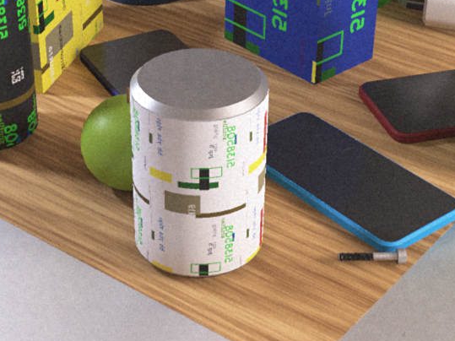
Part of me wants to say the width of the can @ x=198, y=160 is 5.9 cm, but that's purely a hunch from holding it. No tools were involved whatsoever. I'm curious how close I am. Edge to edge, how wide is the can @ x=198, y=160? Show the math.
Depth ~ 60.6 cm
Opposite edges: (132, 162), (265, 162)
Apparent span = 265 - 132 = 133 px
Focal length ~ 1120 px
Real span = depth * apparent span / focal length = 60.6 * 133 / 1120 = 7.2 cm
